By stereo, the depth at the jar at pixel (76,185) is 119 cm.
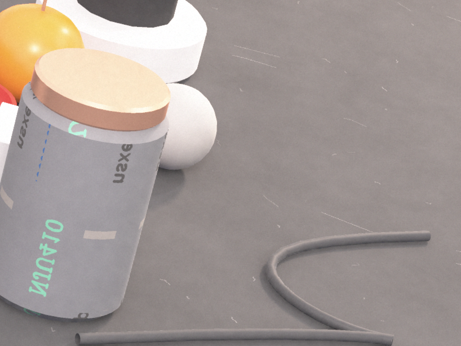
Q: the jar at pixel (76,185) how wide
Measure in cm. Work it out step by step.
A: Distance = 119.0 cm (from the question)
Endpoints: (4, 167), (148, 203)
Apparent size = √((148 − 4)² + (203 − 167)²) = 148 px
Focal length ≈ 2890 px
True size = distance × apparent size ÷ focal length = 119.0 × 148 ÷ 2890 = 6.1 cm
